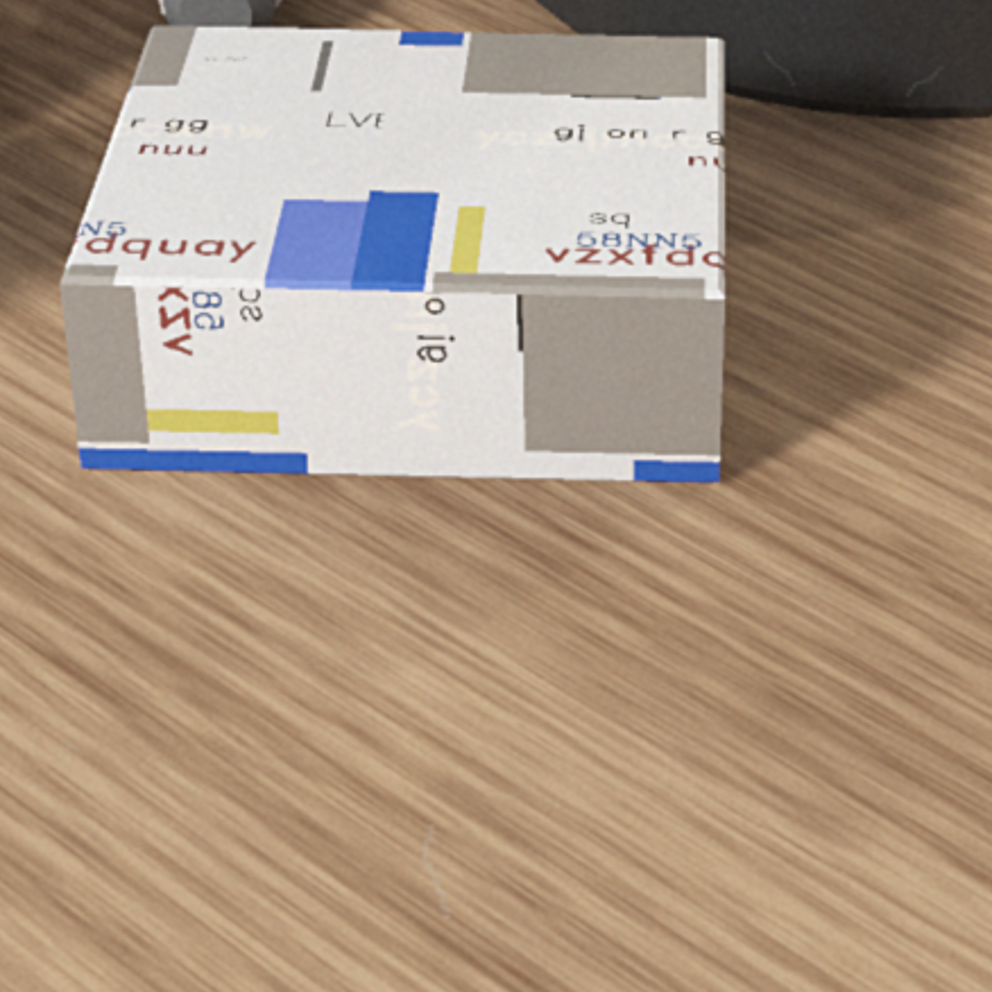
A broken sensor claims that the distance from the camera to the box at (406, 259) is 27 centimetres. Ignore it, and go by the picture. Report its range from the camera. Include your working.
Physical size ≈ 7.8 cm
Edge pixels: (76, 246), (724, 260)
Size in the image = √((724 − 76)² + (260 − 246)²) = 648 px
Focal length ≈ 2920 px
Distance from the camera = focal length × physical size / size in the image = 2920 × 7.8 / 648 = 35.1 cm
